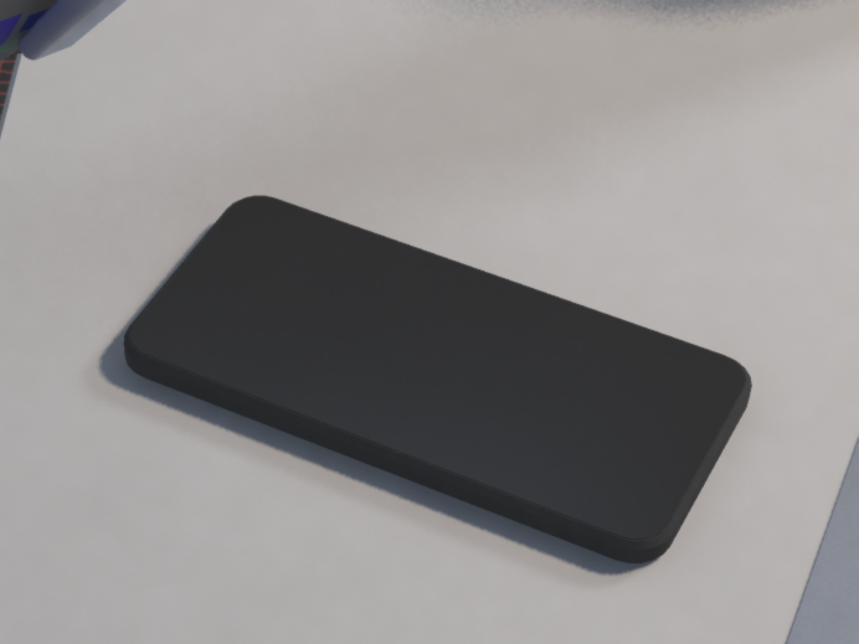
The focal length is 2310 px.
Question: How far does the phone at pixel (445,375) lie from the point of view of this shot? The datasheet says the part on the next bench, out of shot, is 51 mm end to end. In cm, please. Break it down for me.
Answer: True size ≈ 15.3 cm
Edge pixels: (178, 267), (709, 473)
Apparent size = √((709 - 178)² + (473 - 267)²) = 570 px
Distance = focal length · true size / apparent size = 2310 · 15.3 / 570 = 62.0 cm
